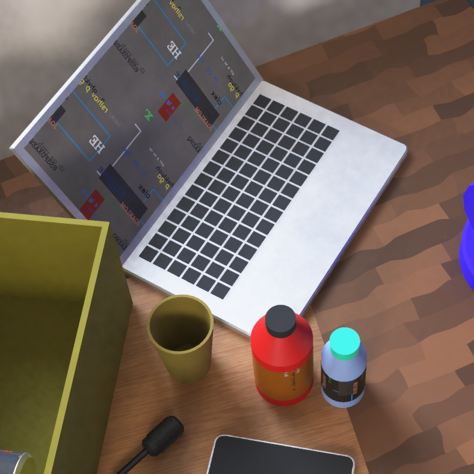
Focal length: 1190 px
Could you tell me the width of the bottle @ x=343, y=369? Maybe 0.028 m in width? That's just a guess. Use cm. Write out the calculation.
Depth ≈ 118.4 cm
Edges: (321, 367), (366, 367)
Size in pixels = 366 − 321 = 45 px
Real size = depth × size in pixels ÷ focal length = 118.4 × 45 ÷ 1190 = 4.5 cm
